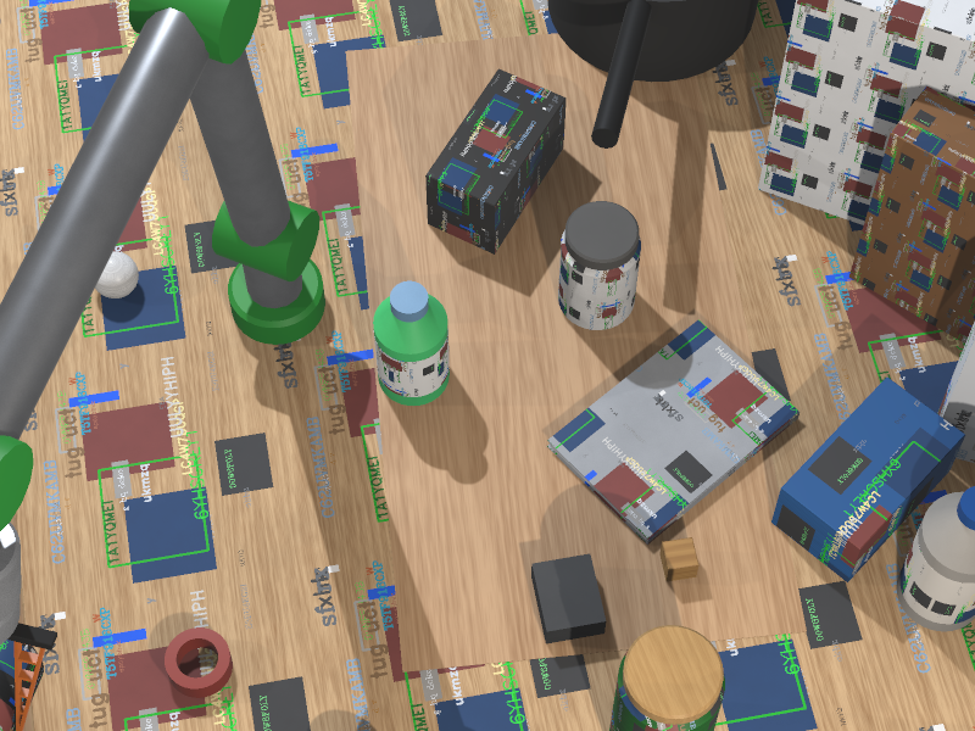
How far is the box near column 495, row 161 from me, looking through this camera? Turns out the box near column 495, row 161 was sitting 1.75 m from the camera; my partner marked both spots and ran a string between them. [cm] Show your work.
Depth = 175.0 cm, as given
Answer: 175.0 cm
